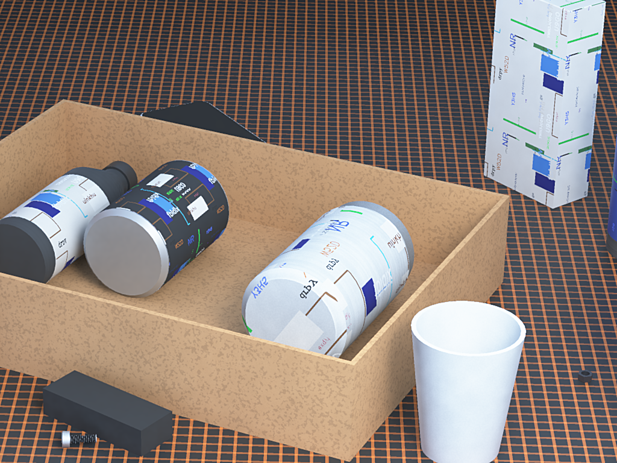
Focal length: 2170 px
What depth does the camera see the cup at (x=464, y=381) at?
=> Its depth is about 1.42 m.
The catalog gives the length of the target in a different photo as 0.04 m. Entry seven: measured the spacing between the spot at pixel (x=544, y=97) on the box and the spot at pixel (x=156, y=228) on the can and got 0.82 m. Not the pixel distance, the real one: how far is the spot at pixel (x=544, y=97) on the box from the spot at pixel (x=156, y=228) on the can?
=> Based on your figure, 0.82 m.
